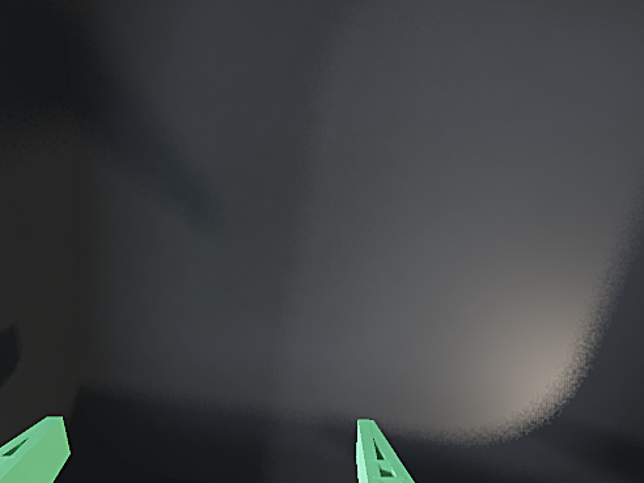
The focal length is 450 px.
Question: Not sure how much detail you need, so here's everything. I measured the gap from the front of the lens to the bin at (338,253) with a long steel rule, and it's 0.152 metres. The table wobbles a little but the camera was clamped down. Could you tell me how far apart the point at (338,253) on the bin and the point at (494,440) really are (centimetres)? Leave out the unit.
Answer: 9.8

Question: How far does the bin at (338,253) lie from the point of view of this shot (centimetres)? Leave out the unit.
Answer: 15.2

